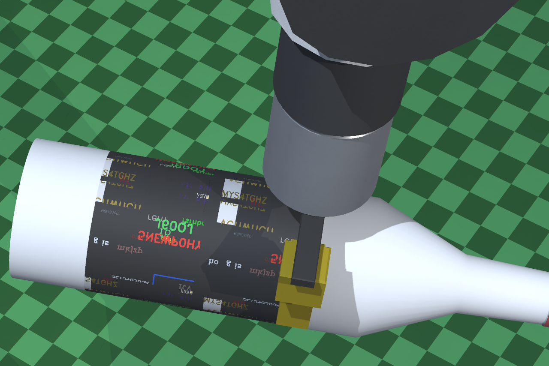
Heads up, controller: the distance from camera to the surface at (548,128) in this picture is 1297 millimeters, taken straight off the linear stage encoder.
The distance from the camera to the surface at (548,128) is 1297 millimeters.
